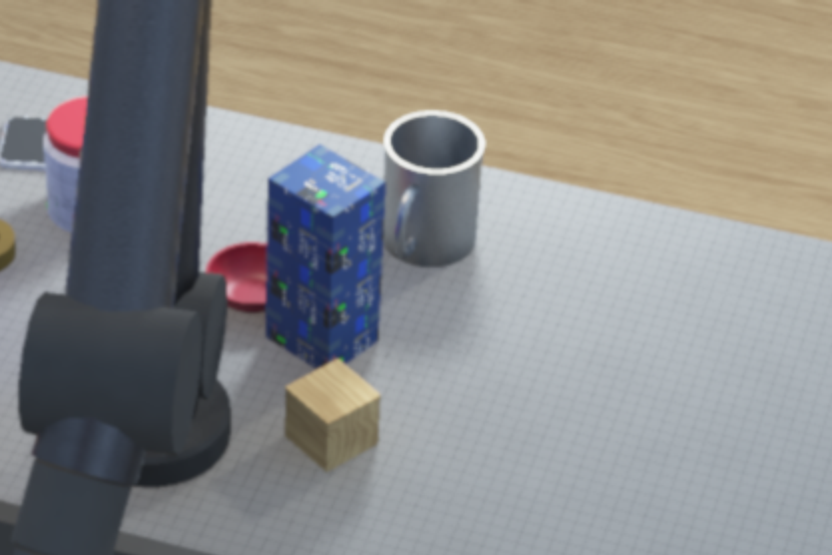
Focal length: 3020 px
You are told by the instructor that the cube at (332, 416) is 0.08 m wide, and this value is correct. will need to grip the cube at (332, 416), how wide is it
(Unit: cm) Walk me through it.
True size ~ 8.0 cm (as stated)
There's nothing to calculate: the width is 8.0 cm.
